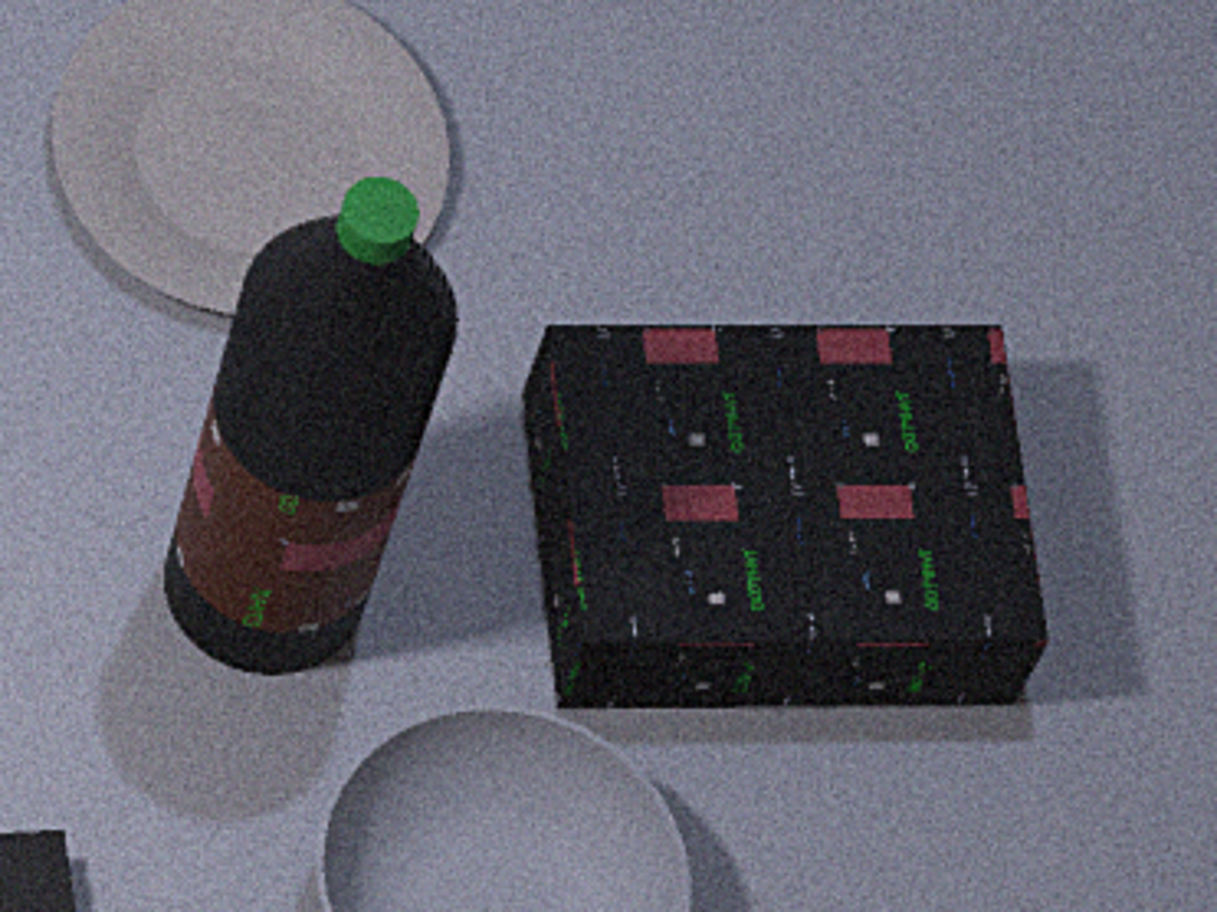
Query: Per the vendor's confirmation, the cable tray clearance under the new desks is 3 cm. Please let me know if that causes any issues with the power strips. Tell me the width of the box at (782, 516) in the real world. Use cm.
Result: about 21 cm
